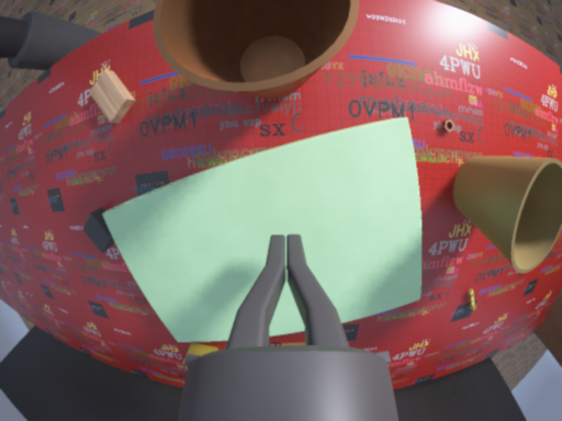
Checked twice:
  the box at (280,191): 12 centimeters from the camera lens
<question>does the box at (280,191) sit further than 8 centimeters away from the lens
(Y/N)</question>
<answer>Y</answer>
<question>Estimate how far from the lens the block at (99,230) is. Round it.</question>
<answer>14 centimeters</answer>
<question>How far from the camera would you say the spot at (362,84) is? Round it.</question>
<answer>12 centimeters</answer>
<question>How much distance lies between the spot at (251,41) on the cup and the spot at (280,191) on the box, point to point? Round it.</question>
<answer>9 centimeters</answer>
